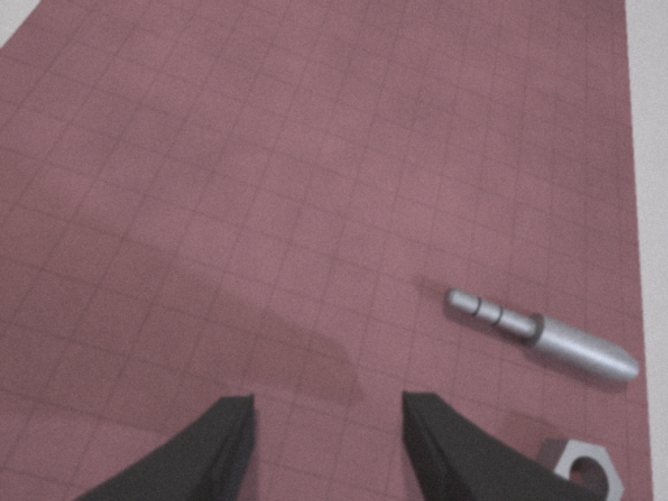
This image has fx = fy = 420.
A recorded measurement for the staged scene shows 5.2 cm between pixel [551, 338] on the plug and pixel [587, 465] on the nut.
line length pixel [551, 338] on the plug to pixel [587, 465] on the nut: 5.2 cm.
